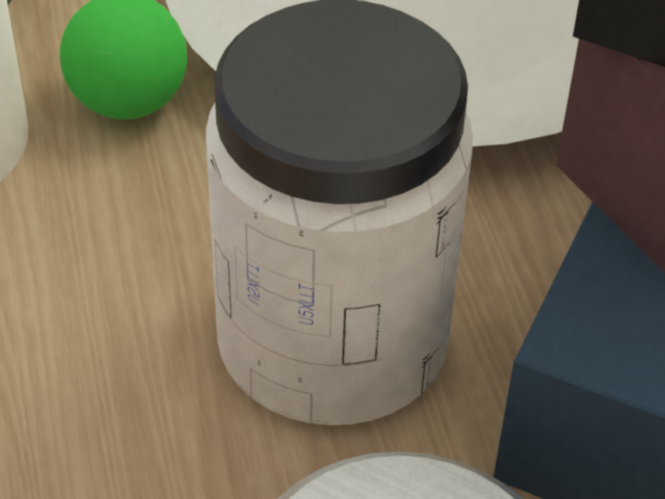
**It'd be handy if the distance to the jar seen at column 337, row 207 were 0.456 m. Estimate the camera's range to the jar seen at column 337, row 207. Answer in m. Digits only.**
0.387

